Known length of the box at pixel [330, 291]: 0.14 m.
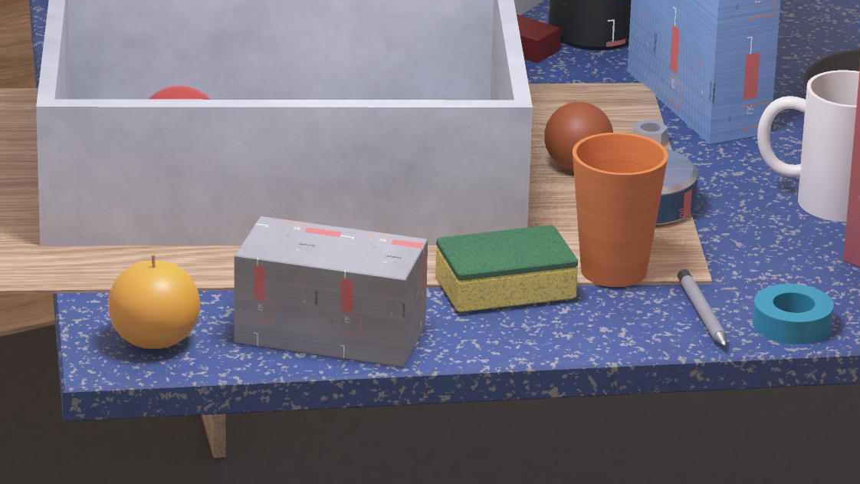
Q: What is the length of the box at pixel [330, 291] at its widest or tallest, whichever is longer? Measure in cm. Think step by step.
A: Real size = 14.0 cm (given)
There's nothing to calculate: the length is 14.0 cm.
